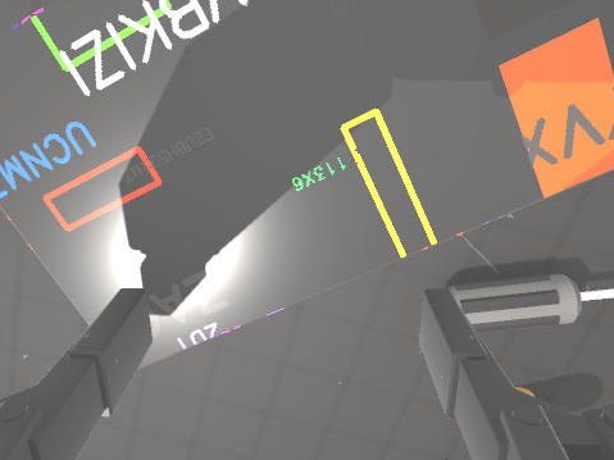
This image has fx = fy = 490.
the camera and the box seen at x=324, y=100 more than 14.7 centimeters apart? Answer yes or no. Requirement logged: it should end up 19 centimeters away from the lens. no
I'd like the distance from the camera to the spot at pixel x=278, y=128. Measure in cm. 12 centimeters
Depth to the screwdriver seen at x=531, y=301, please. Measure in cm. 19.6 centimeters
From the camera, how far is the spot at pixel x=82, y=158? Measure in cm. 12.5 centimeters
